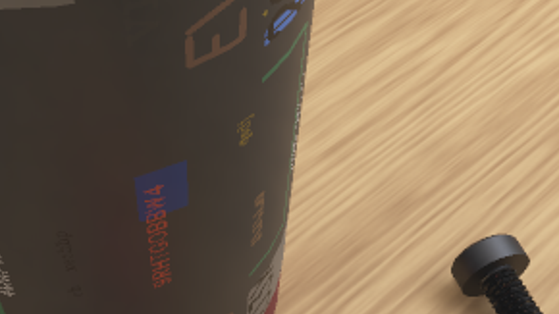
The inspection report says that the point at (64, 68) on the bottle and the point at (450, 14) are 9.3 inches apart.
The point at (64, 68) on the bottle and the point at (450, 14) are 9.3 inches apart.
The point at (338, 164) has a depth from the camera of 10.6 inches.
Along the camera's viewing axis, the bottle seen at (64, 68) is 4.2 inches out.
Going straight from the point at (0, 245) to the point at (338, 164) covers 5.7 inches.
